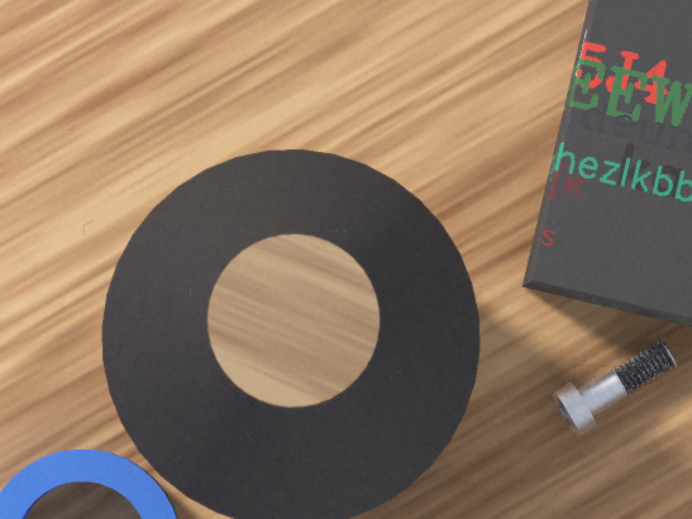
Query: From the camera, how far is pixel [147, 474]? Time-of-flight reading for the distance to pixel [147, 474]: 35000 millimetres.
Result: About 1041 millimetres, going by the photo. Is 35000 millimetres a typo?
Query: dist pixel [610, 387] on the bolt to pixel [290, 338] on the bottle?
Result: 301 millimetres
